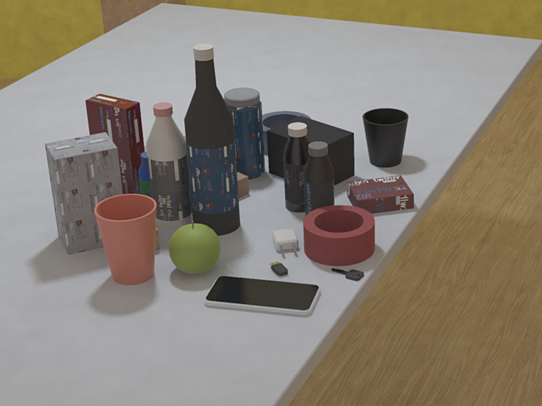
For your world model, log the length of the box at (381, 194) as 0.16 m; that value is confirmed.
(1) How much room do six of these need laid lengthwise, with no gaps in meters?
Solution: 0.96
